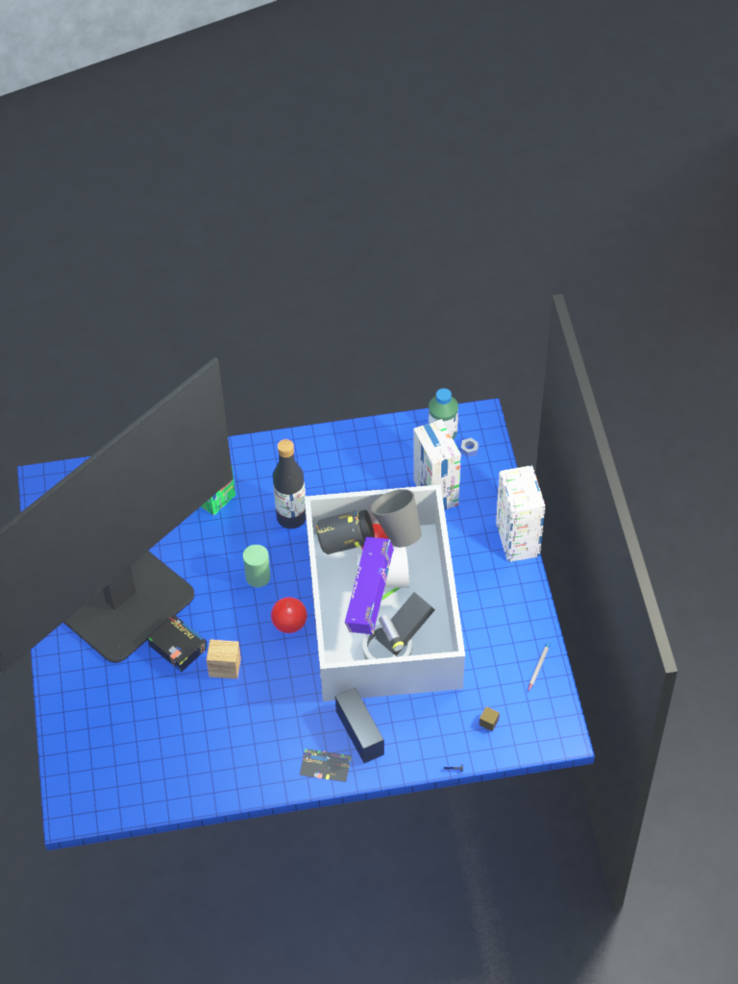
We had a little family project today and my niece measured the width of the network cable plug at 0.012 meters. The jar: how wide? Approximately 0.07 meters.
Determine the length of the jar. Approximately 0.1 meters.
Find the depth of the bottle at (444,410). Approximately 3.72 meters.
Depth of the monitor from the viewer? Approximately 3.37 meters.
